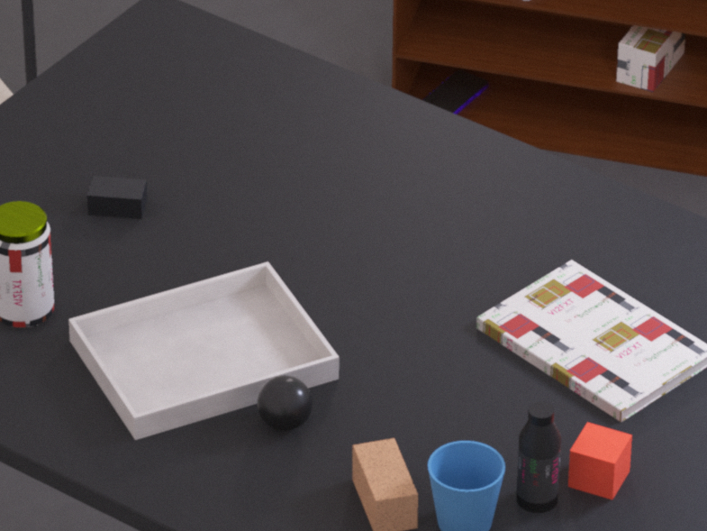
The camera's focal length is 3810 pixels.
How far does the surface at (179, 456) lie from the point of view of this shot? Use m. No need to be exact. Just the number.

4.6

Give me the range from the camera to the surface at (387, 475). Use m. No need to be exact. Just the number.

4.5

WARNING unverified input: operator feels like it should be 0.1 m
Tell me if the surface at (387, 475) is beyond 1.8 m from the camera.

Yes

